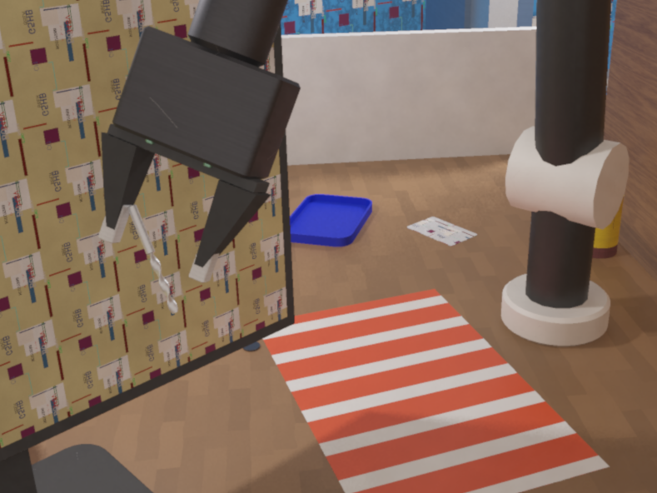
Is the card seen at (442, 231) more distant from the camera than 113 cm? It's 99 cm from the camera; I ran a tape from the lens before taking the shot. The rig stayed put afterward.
Nope.
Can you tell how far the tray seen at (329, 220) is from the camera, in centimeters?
The camera is 102.2 cm from the tray seen at (329, 220).
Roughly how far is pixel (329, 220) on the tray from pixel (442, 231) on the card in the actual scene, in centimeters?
It comes to 13.5 cm.
